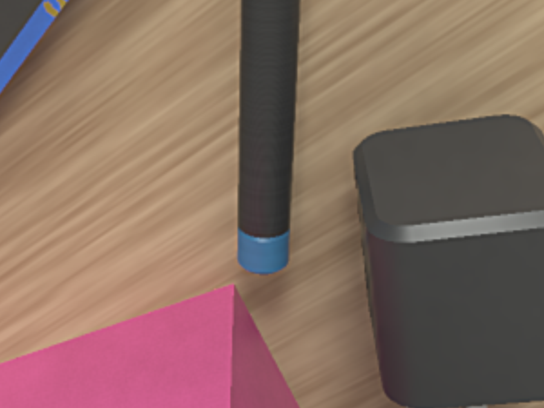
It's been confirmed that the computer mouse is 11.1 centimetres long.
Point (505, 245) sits 18.4 centimetres from the camera.
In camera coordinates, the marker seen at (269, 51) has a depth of 19.9 centimetres.
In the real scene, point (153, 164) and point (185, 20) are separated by 3.5 centimetres, point to point.
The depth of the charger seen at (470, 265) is 18.6 centimetres.
